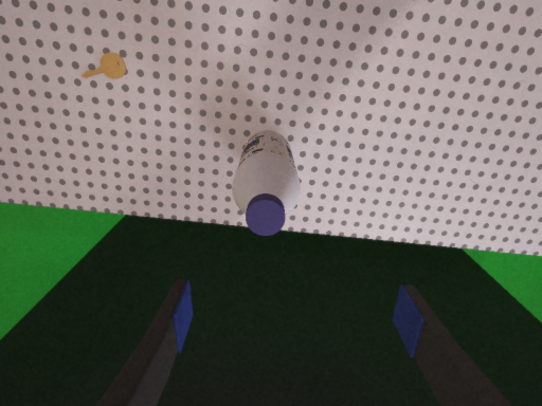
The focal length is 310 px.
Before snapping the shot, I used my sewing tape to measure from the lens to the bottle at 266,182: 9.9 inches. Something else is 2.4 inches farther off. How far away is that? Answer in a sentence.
That would be 12.3 inches.
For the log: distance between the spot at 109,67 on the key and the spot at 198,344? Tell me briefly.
20.8 inches
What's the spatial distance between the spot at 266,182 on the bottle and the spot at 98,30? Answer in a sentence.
I get 11.1 inches.
